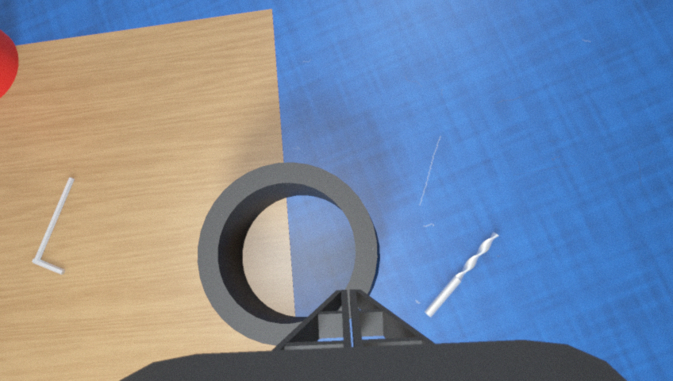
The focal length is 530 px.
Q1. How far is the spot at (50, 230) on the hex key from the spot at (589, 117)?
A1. 355 millimetres

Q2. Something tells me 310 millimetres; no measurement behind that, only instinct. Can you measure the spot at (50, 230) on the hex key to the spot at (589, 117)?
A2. 355 millimetres

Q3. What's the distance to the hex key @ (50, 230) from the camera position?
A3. 354 millimetres

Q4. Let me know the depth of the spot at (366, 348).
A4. 62 millimetres

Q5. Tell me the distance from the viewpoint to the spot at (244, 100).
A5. 355 millimetres

